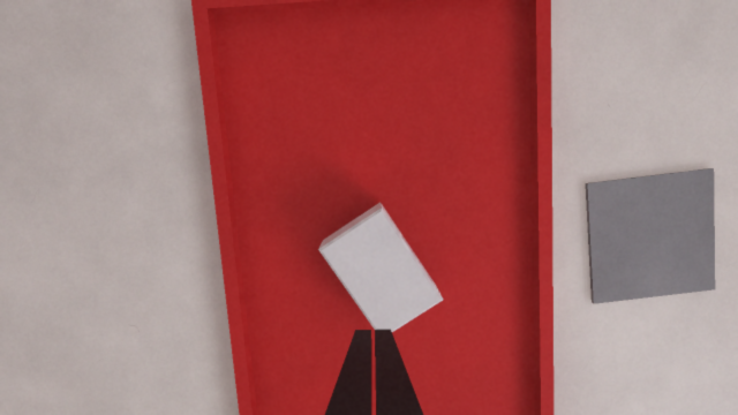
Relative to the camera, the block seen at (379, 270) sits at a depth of 19.7 cm.
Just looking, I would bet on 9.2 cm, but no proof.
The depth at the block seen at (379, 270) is 19.7 cm.
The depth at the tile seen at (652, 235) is 22.1 cm.
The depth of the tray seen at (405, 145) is 21.3 cm.
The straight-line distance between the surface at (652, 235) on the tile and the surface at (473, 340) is 11.3 cm.
